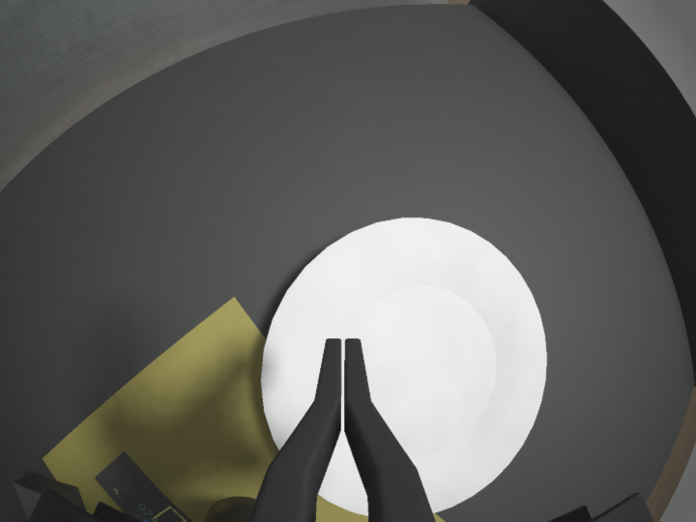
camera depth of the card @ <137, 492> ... 5.5 in
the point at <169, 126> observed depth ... 8.7 in
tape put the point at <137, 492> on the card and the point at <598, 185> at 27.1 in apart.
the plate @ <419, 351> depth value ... 8.8 in
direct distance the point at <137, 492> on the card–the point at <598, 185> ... 27.1 in
